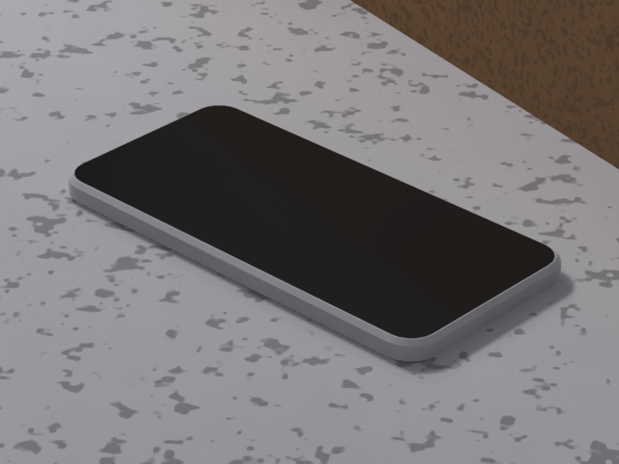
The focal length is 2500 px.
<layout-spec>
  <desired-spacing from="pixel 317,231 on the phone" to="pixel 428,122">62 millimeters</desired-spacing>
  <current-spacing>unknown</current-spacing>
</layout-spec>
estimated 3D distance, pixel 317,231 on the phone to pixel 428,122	96 millimeters
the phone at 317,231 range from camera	759 millimeters
